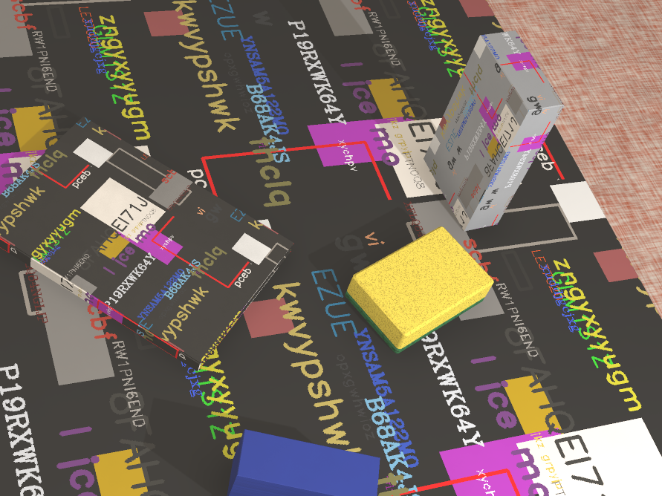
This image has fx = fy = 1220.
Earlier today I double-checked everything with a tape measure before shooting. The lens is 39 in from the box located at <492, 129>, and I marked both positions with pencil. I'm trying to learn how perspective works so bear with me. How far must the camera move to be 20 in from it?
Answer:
That comes to 19 in.
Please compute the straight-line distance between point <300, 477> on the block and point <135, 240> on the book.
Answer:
9.6 in
